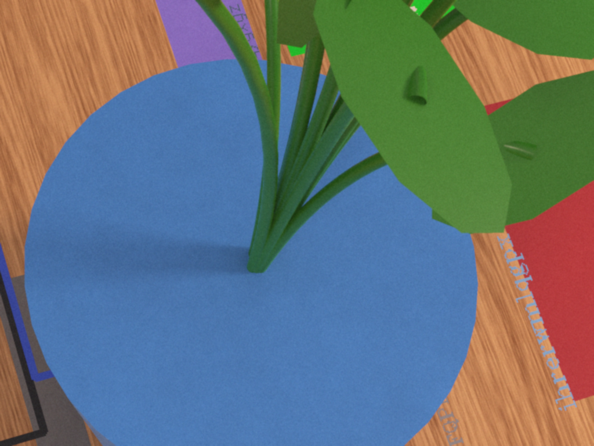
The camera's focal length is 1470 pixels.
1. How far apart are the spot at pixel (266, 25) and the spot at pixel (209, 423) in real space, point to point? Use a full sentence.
Taking depth into account, the spot at pixel (266, 25) and the spot at pixel (209, 423) are 127 millimeters apart.
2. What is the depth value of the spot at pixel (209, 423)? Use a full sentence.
The depth at the spot at pixel (209, 423) is 452 millimeters.
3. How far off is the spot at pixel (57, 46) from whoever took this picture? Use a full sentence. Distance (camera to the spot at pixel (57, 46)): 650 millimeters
The camera sees the spot at pixel (57, 46) at a depth of 650 millimeters.
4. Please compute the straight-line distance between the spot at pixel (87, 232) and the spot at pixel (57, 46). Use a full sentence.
From the spot at pixel (87, 232) to the spot at pixel (57, 46) it is 193 millimeters.
